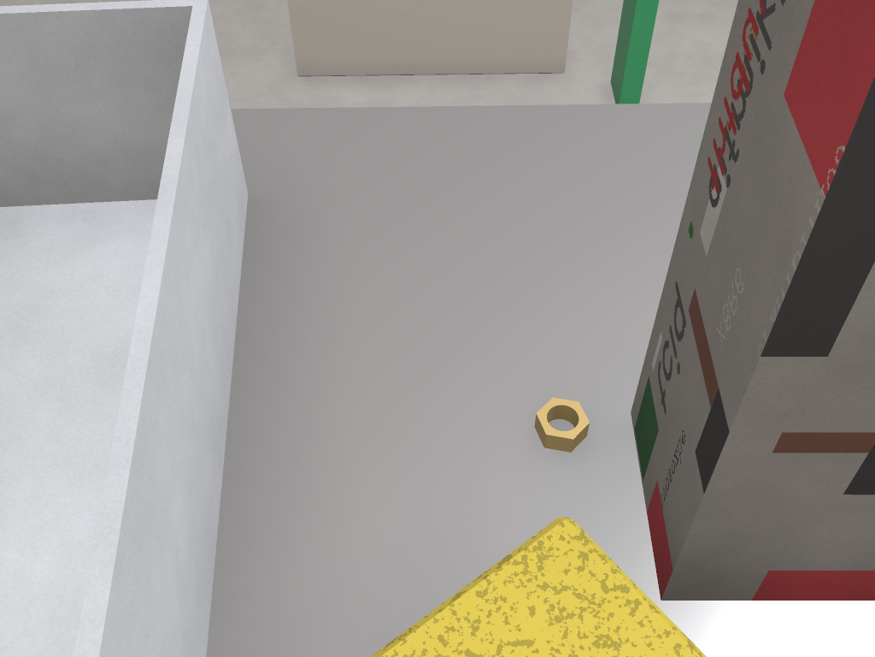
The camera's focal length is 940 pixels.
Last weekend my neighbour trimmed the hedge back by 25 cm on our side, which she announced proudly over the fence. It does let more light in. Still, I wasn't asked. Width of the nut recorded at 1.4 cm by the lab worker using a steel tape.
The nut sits 25.9 cm from the camera.
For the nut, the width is 1.4 cm.
